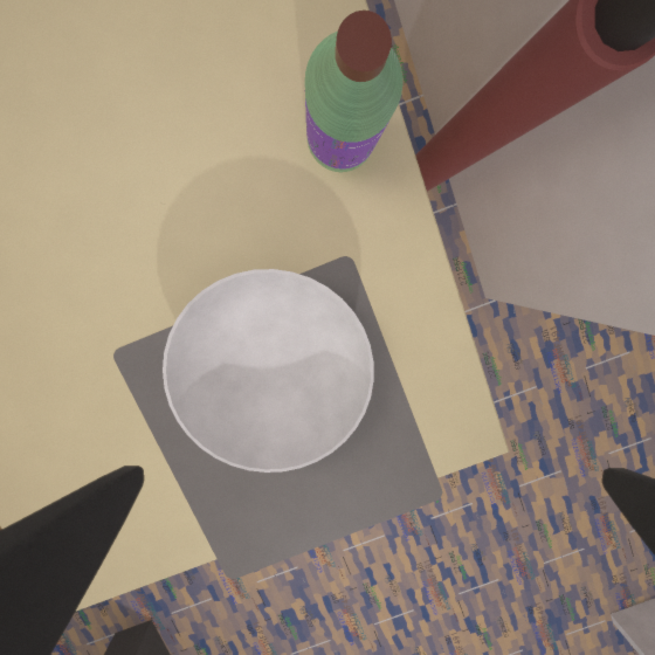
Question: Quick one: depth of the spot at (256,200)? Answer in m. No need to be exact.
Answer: About 0.39 meters.

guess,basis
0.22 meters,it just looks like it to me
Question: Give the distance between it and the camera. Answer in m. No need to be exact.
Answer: About 0.39 meters.

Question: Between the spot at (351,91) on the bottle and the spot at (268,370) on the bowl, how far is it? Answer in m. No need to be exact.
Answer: About 0.26 meters.

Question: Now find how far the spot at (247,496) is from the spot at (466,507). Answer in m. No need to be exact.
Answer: About 1.07 meters.

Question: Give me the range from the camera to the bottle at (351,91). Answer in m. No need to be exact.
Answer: About 0.24 meters.

